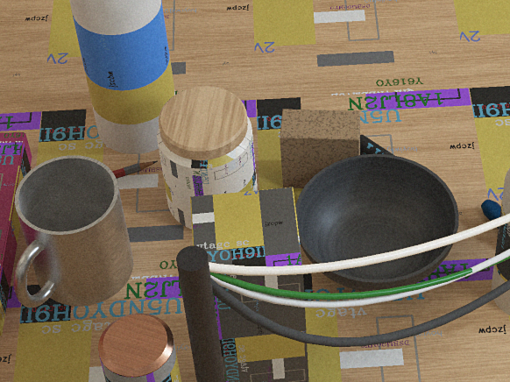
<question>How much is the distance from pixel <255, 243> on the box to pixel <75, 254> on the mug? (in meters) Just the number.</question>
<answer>0.218</answer>
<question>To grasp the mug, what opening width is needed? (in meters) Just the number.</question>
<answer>0.084</answer>
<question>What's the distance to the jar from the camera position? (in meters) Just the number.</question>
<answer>1.109</answer>
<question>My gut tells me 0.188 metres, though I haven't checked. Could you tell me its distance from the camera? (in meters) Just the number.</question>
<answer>1.109</answer>
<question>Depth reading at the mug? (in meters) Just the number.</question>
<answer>1.09</answer>
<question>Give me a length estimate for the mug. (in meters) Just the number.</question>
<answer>0.125</answer>
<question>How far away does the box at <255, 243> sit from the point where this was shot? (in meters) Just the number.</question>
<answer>0.934</answer>
